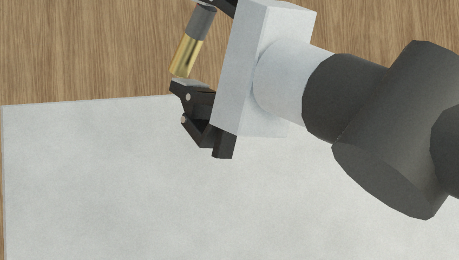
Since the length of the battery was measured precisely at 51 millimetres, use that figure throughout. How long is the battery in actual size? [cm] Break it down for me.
Actual size = 5.1 cm (given)
No estimate is needed, so the answer is 5.1 cm.
